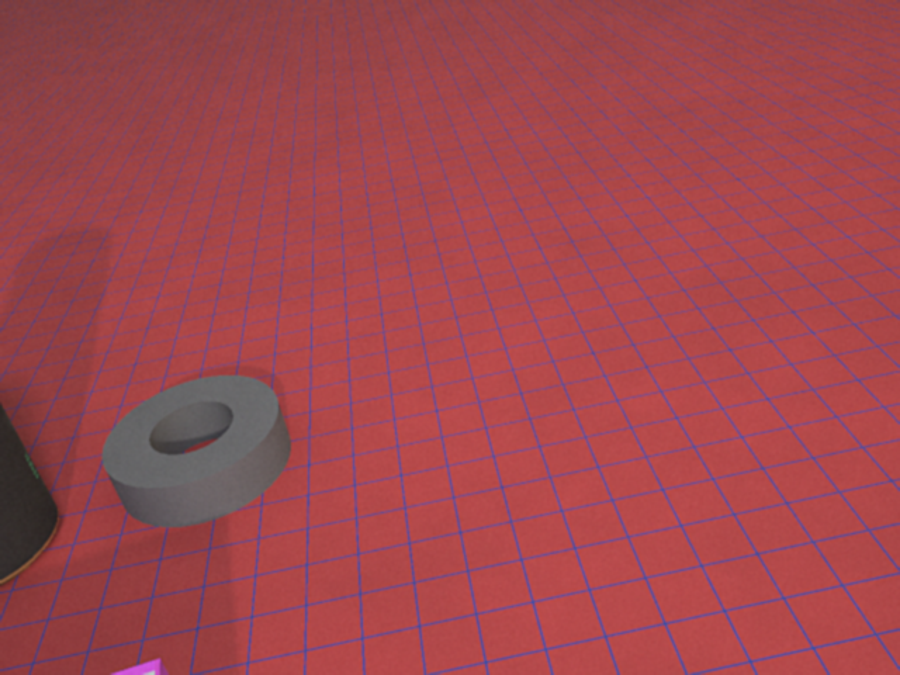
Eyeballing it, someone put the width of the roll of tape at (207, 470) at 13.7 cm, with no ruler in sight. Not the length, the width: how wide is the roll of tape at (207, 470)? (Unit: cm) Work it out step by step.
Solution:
Depth ~ 31.5 cm
Edges: (117, 490), (280, 411)
Size in the image = sqrt((280 - 117)**2 + (490 - 411)**2) = 181 px
Focal length ~ 860 px
Physical size = depth * size in the image / focal length = 31.5 * 181 / 860 = 6.6 cm
